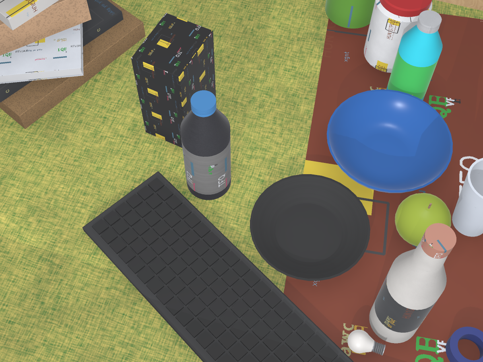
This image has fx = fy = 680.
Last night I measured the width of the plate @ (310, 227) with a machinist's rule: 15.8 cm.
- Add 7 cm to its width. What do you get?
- 22.8 cm
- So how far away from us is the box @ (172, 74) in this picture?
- roughly 84.8 cm
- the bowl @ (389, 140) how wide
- roughly 17.4 cm
